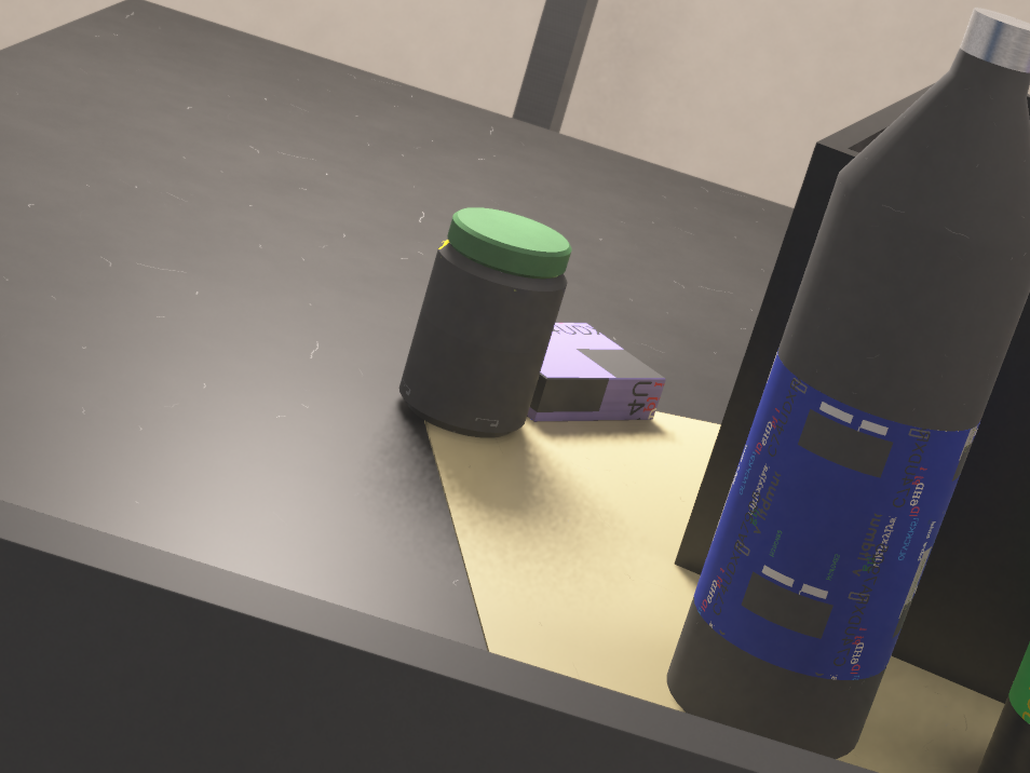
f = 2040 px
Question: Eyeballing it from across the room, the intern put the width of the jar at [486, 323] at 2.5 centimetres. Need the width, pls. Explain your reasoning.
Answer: Depth ≈ 106.1 cm
Endpoints: (422, 305), (548, 341)
Apparent size = √((548 - 422)² + (341 - 305)²) = 131 px
Real size = depth · apparent size / focal length = 106.1 · 131 / 2040 = 6.8 cm
